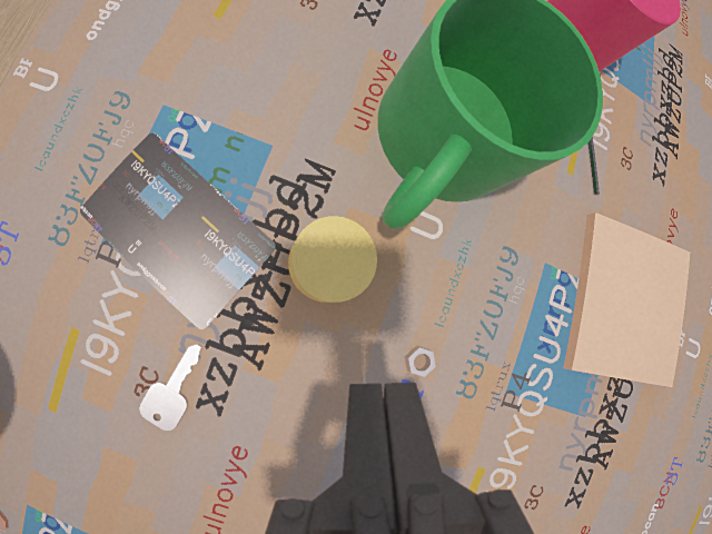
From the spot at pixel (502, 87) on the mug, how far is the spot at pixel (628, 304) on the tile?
147 mm
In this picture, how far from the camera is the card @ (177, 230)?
214 mm
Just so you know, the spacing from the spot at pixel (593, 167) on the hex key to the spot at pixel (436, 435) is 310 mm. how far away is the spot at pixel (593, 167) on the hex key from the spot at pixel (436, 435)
310 mm
